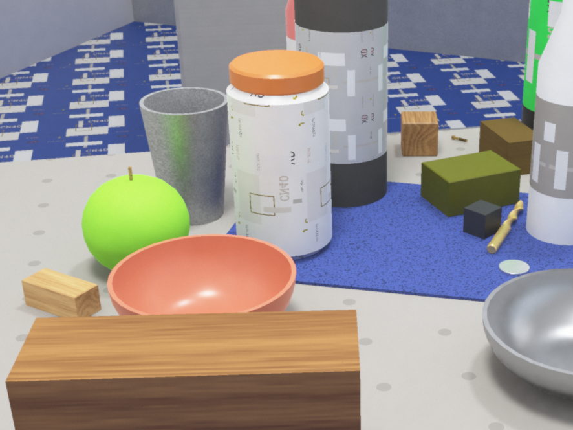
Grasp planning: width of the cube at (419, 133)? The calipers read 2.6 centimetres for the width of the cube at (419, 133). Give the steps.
Actual size = 2.6 cm (your figure)
No estimate is needed, so the answer is 2.6 cm.
